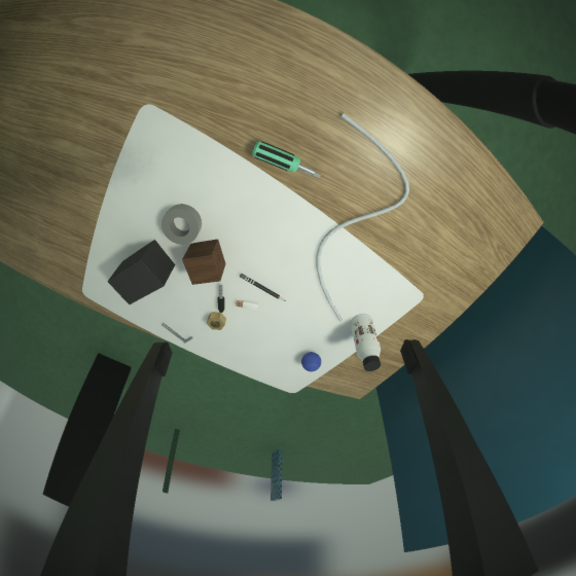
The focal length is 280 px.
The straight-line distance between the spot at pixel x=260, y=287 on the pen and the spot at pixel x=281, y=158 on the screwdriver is 22 cm.
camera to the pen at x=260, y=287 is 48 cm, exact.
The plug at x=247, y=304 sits 50 cm from the camera.
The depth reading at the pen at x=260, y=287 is 48 cm.
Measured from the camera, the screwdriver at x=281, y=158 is 33 cm away.
